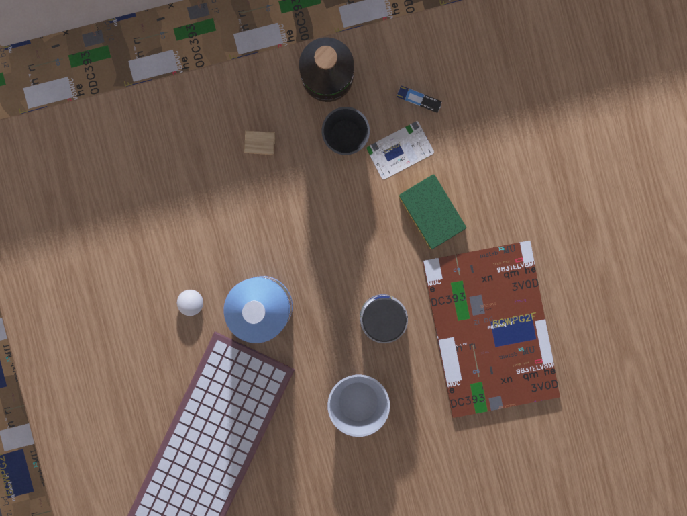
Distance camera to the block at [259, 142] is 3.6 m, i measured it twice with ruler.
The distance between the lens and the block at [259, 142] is 3.6 m.
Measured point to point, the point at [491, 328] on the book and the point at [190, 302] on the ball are 0.53 m apart.
